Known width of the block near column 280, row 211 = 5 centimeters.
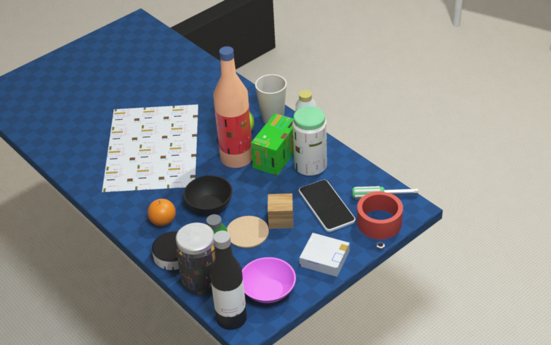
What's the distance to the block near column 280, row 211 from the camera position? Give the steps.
Actual span = 5.0 cm (your figure)
Endpoints: (267, 211), (292, 211)
Span in pixels = 292 - 267 = 25 px
Focal length: about 950 px
Distance from the camera = focal length * actual span / span in pixels = 950 * 5.0 / 25 = 190.0 cm
